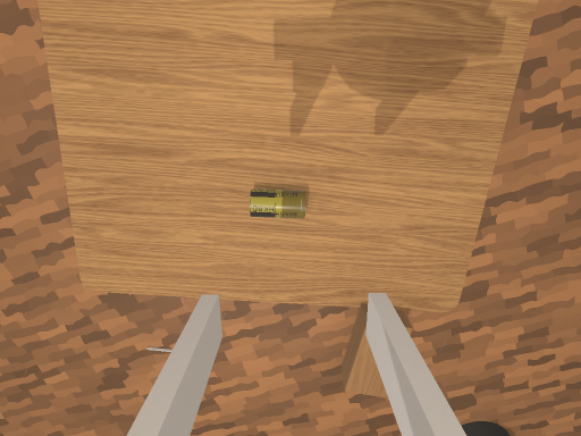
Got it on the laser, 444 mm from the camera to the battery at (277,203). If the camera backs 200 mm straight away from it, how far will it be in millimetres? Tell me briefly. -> That would be 644 mm.
